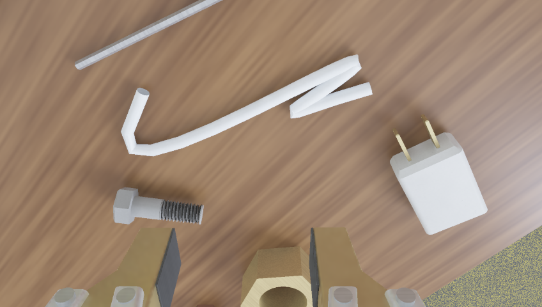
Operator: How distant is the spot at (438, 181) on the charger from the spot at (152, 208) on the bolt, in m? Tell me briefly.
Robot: ~0.128 m
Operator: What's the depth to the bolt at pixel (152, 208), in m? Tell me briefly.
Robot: Approximately 0.191 m.
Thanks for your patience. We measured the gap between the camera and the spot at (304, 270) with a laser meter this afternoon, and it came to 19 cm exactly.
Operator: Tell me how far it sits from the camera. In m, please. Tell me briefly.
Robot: 0.19 m.
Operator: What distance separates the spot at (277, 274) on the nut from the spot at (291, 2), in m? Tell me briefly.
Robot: Straight line: 0.116 m.
